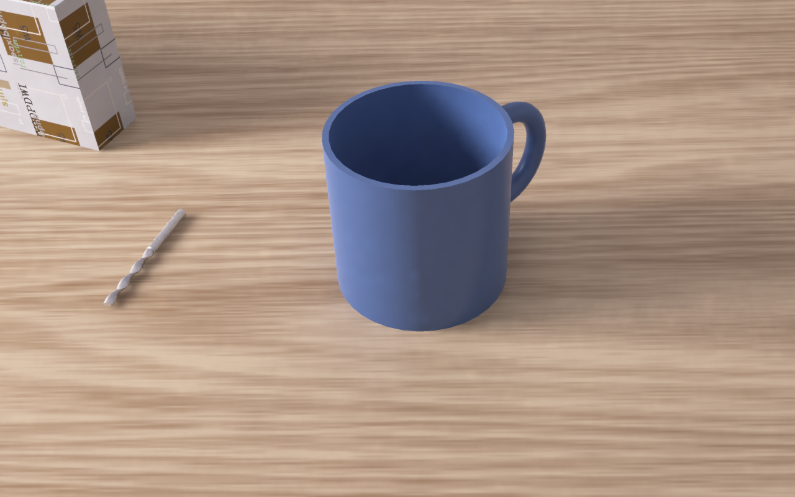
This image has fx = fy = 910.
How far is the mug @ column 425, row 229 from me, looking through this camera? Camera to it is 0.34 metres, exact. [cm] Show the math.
Depth = 34.0 cm (from the question)
There's nothing to calculate: the depth is 34.0 cm.
